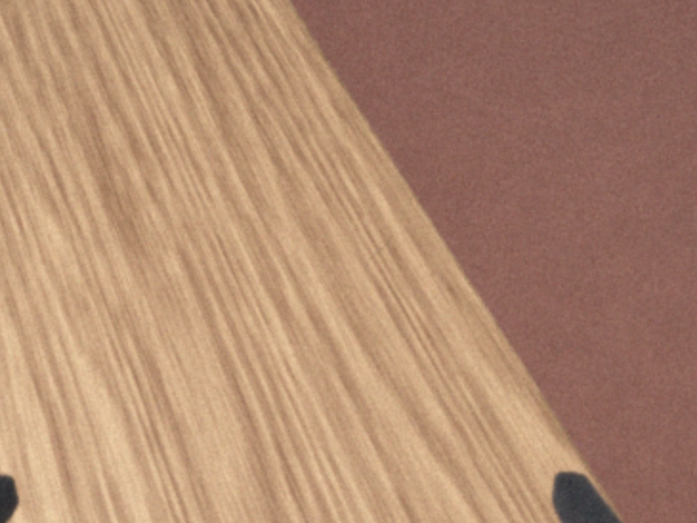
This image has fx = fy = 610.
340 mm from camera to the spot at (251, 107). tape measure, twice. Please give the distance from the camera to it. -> 340 mm
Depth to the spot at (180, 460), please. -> Approximately 254 mm
